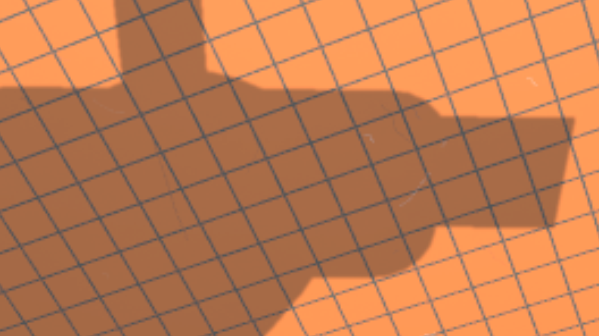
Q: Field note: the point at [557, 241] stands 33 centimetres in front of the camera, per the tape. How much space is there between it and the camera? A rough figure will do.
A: 33 centimetres
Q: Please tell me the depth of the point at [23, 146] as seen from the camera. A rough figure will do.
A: 31 centimetres
